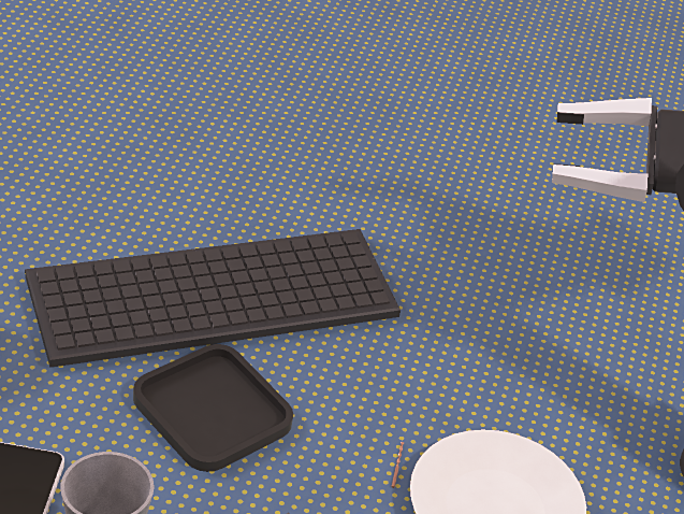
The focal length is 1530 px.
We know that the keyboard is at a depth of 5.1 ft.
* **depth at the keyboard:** 5.1 ft
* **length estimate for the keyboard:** 1.2 ft
